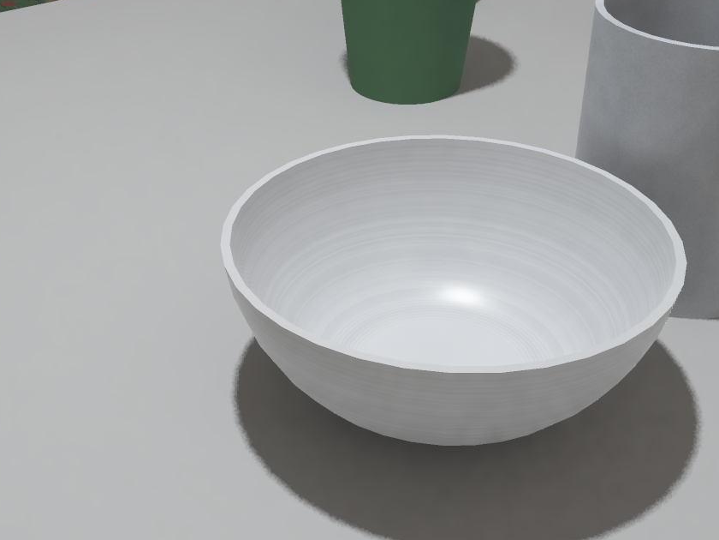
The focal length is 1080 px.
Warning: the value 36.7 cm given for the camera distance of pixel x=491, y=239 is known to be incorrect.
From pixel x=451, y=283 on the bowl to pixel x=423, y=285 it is 1.1 cm.
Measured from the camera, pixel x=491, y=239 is 41.4 cm away.
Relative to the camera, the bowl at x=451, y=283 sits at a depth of 41.4 cm.
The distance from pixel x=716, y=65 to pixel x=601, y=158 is 5.7 cm.
